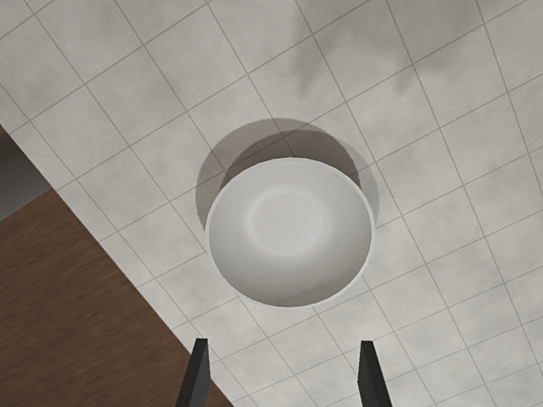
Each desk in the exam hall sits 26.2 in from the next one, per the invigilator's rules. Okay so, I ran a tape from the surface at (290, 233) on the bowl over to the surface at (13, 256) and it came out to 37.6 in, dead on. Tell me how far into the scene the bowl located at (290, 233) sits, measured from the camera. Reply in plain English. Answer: That's 13 in.
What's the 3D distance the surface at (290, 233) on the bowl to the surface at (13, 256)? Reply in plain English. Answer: Using the given value, 37.6 in.
